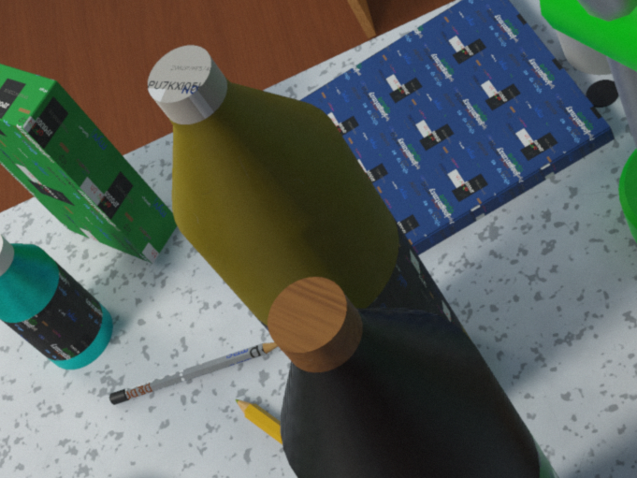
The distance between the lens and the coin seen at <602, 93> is 840 mm.
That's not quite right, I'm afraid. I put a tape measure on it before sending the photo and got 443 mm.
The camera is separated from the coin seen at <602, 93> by 443 mm.
